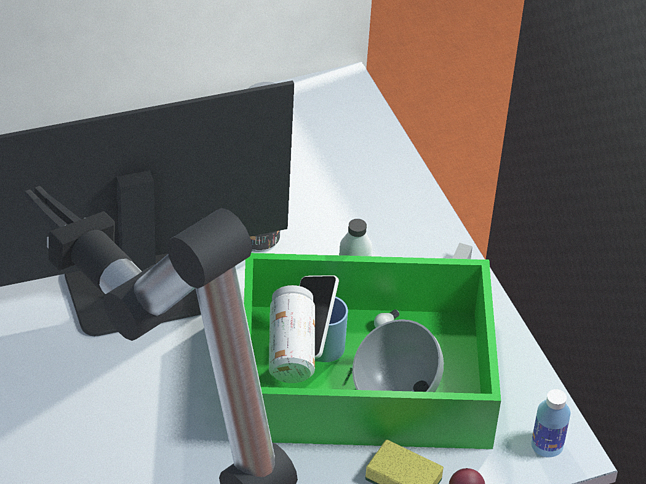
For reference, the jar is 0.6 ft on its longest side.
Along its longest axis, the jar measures 0.6 ft.
